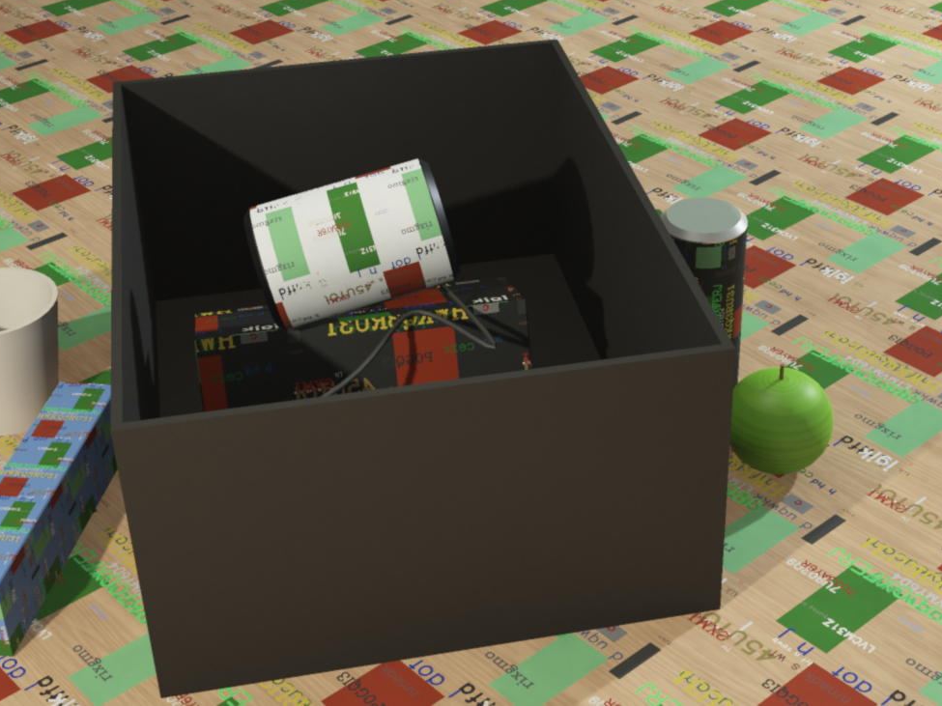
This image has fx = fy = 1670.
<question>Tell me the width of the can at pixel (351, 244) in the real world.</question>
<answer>72 millimeters wide.</answer>
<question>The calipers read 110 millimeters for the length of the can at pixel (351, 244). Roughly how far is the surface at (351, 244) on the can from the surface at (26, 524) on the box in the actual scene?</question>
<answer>It comes to 235 millimeters.</answer>
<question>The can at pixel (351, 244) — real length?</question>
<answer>It's 110 millimeters, as stated.</answer>
